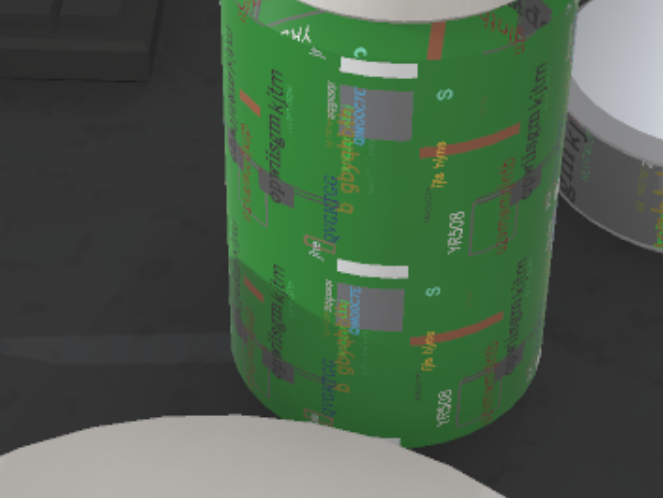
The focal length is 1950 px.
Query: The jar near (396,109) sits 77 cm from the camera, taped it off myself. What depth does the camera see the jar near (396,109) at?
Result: 77 cm
